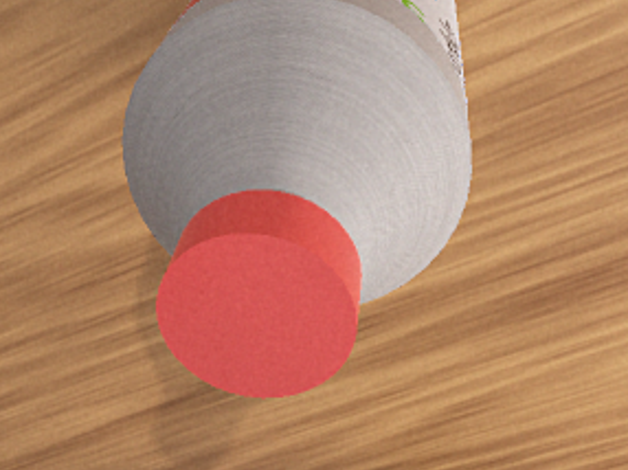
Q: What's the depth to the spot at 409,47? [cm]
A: Approx. 16 centimetres
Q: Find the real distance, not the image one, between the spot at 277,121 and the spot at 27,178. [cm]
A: Approx. 19 centimetres
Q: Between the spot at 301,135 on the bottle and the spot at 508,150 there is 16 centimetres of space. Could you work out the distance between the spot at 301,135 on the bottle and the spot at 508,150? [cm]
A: 16 centimetres
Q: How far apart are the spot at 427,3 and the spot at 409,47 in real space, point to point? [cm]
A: Approx. 3 centimetres
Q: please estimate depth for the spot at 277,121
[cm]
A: Approx. 14 centimetres
